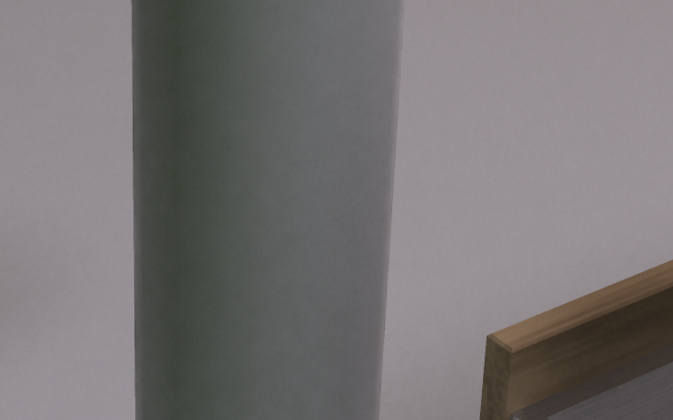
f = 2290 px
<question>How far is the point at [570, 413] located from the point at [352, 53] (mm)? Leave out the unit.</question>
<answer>332</answer>
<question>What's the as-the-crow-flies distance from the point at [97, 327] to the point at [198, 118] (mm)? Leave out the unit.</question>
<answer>567</answer>
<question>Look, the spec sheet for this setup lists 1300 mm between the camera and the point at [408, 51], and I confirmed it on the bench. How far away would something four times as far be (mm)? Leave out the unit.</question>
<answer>5200</answer>
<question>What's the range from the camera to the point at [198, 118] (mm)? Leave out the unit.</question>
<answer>460</answer>
